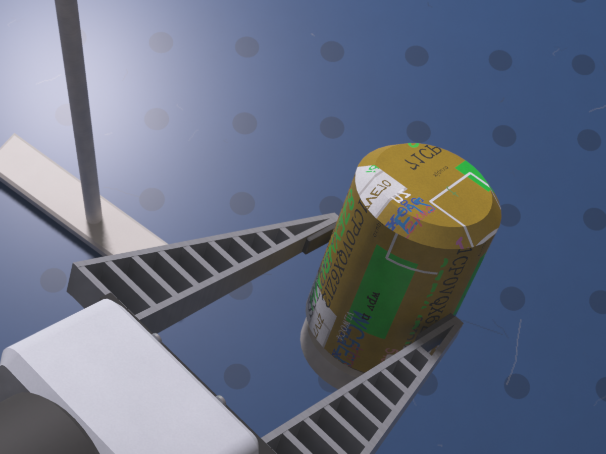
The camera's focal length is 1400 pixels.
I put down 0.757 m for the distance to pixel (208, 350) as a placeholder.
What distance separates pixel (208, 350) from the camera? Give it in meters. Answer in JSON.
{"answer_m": 0.889}

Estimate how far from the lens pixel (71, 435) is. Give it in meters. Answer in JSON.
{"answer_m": 0.443}

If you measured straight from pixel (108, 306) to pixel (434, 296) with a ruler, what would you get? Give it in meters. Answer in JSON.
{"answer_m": 0.132}

